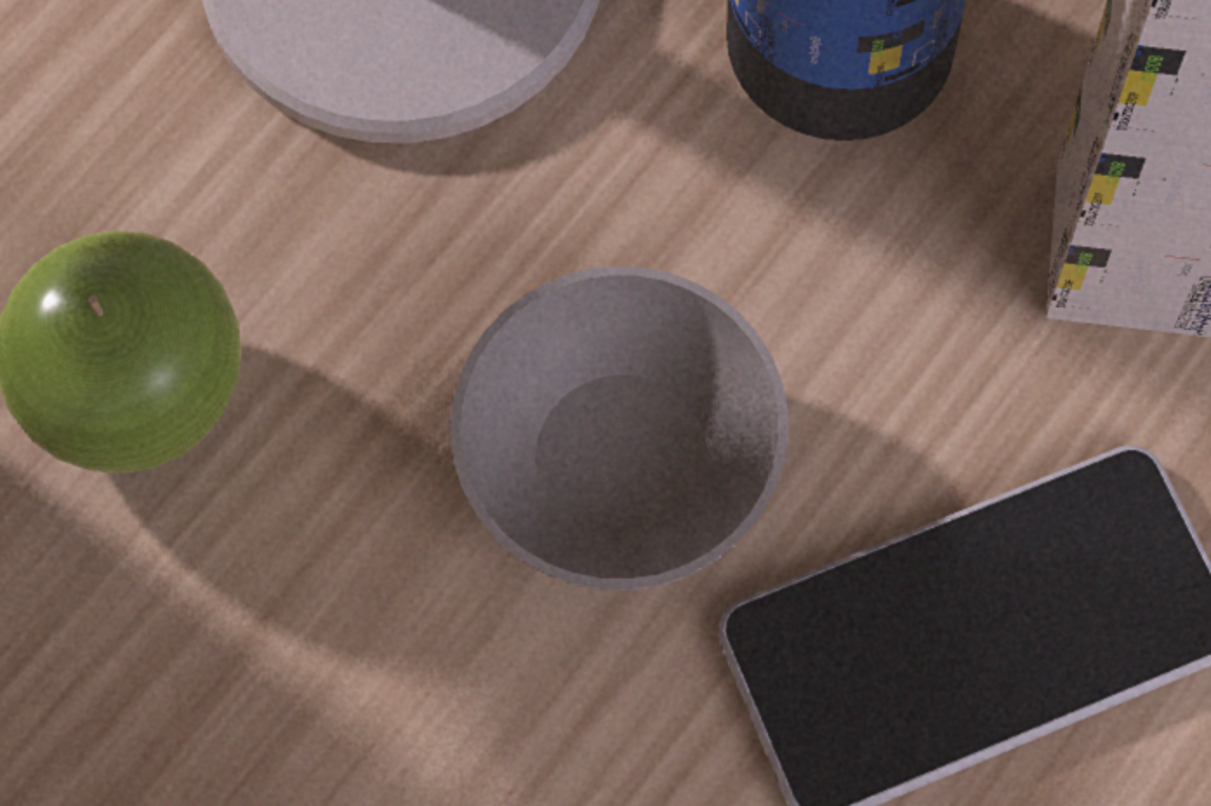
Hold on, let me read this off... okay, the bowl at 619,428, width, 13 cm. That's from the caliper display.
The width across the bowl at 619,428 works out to 13 cm.
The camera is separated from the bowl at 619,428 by 117 cm.
